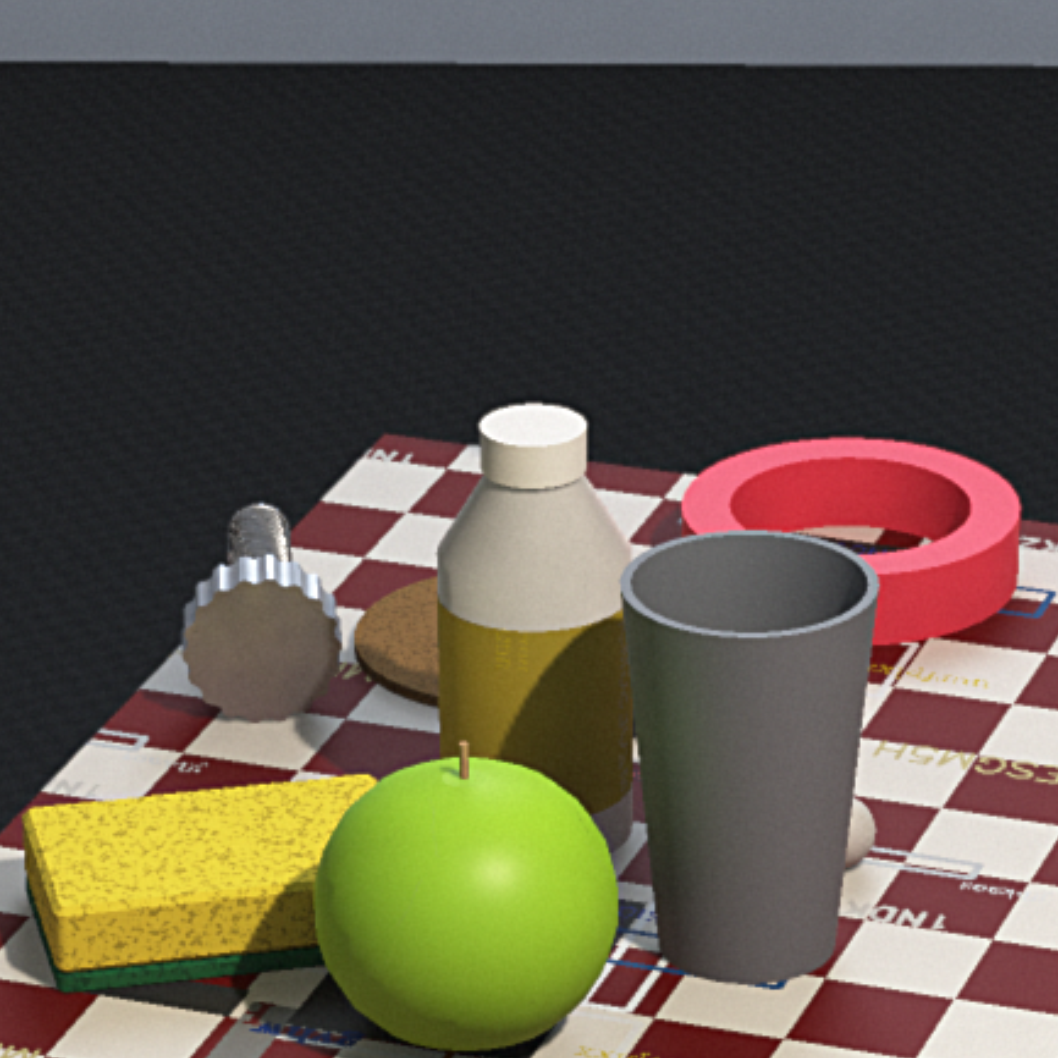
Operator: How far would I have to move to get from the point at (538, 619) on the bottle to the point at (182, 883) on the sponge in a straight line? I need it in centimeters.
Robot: They're about 13 cm apart.
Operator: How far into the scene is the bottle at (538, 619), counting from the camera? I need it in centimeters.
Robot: 184 cm from the camera.
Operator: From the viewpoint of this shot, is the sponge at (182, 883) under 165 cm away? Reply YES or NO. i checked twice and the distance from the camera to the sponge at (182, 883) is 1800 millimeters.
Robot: NO
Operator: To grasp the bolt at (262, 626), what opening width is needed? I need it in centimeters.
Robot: 4 cm wide.
